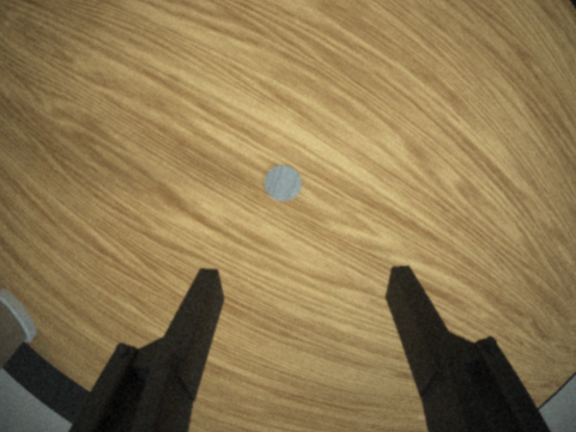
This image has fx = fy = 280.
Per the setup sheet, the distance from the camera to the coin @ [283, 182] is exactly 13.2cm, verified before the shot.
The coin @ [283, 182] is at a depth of 13.2cm.
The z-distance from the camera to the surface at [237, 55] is 11.1cm.
